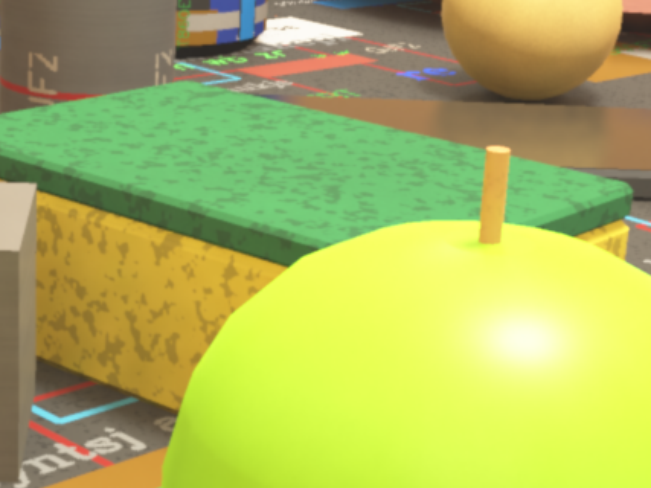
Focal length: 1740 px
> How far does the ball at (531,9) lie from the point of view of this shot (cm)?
52.8 centimetres
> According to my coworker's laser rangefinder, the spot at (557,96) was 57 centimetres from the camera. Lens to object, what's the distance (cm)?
57 centimetres
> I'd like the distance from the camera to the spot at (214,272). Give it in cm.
28.3 centimetres
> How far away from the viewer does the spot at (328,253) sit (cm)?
19.2 centimetres
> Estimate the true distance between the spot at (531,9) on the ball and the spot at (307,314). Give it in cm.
36.4 centimetres
